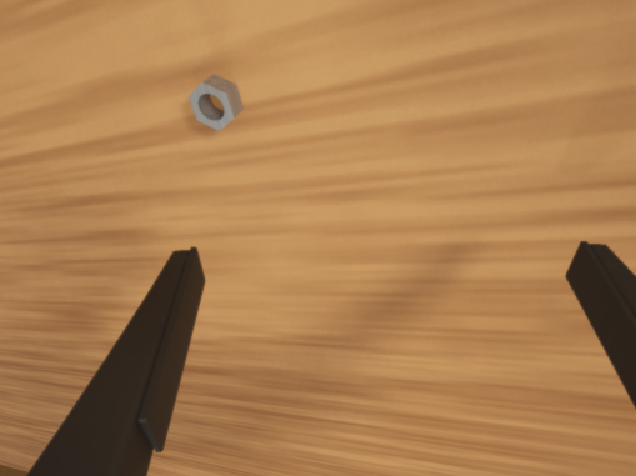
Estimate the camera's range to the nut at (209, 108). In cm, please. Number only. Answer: 10.6
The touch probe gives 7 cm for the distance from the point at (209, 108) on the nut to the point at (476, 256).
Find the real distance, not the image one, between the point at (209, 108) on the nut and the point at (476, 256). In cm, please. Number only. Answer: 7
